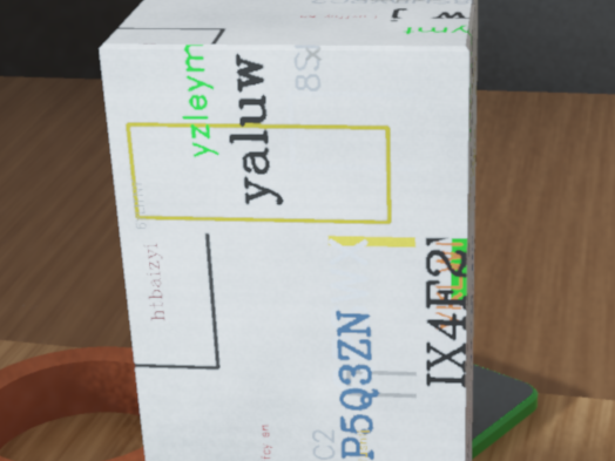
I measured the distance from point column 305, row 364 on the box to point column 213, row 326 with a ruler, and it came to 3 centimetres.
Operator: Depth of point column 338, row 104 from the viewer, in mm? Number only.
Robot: 386
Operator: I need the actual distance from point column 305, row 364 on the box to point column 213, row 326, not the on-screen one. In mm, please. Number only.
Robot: 30
